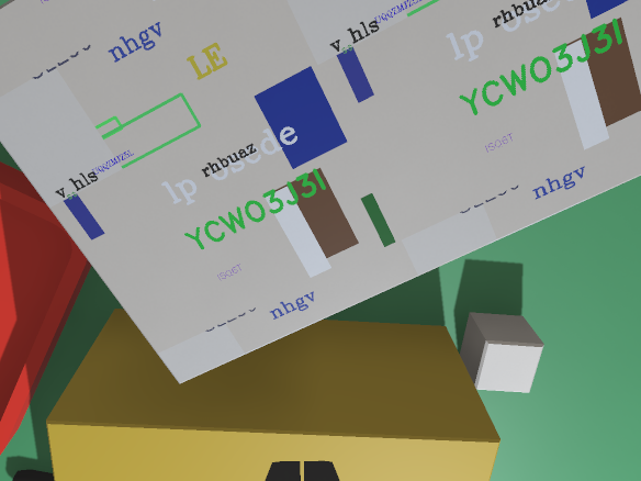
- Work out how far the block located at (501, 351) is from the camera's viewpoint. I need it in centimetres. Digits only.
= 24.1
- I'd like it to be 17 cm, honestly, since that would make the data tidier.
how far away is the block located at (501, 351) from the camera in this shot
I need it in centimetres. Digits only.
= 24.1
